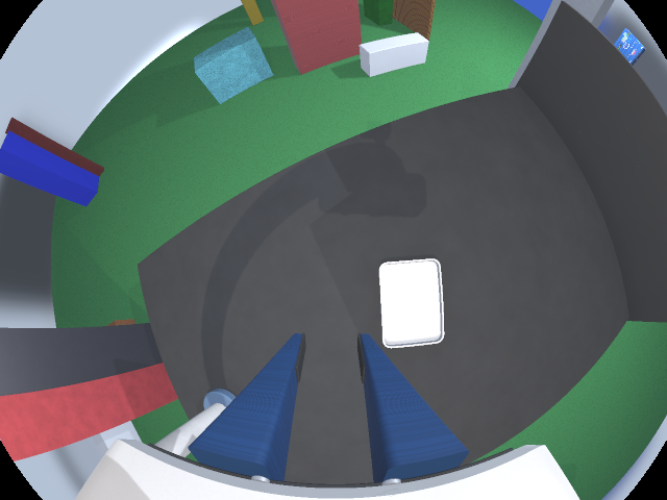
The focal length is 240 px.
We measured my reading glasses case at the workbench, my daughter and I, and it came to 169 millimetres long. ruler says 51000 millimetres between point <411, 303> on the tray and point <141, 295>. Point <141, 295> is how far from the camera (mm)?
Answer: ~1439 millimetres
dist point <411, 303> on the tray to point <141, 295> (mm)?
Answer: Roughly 1988 millimetres. The 51000 millimetres figure must have the wrong number or unit.
